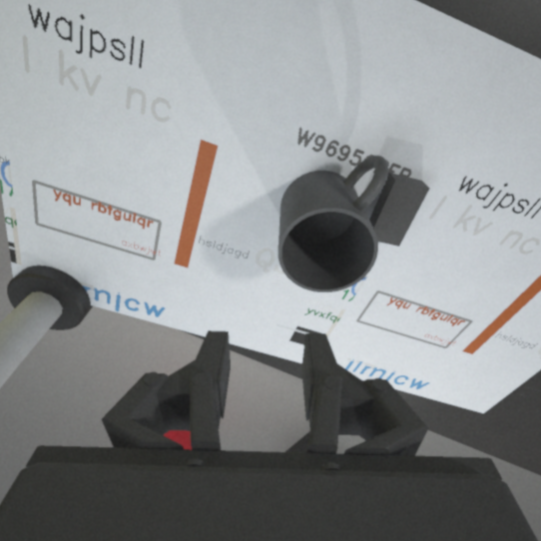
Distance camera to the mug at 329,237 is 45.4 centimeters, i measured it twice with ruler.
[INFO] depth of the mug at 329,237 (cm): 45.4
